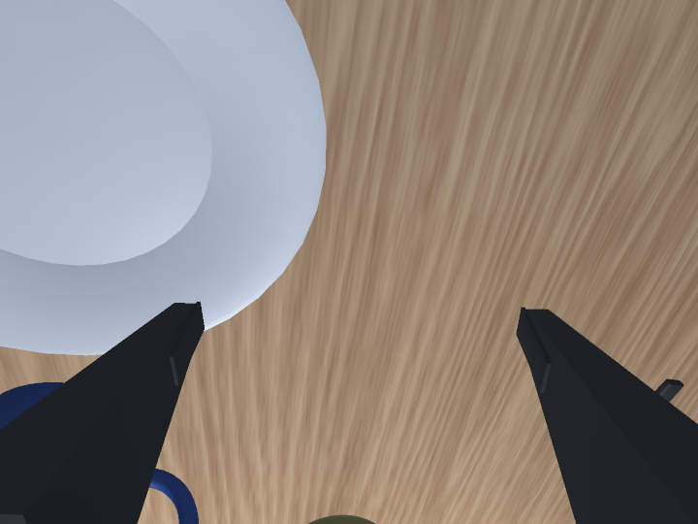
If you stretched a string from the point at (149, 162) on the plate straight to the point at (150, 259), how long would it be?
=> 4.4 cm.
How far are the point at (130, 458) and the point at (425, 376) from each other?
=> 22.9 cm.
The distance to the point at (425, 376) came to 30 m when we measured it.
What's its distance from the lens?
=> About 30 cm, going by the photo. Is 30 m a typo?
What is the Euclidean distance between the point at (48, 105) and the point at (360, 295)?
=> 15 cm.
